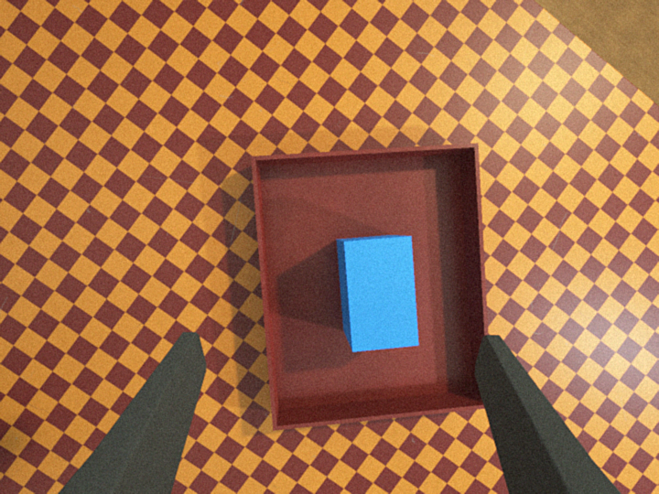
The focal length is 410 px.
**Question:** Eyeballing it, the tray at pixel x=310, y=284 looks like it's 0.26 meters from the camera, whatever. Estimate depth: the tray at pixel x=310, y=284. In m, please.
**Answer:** approximately 0.301 meters

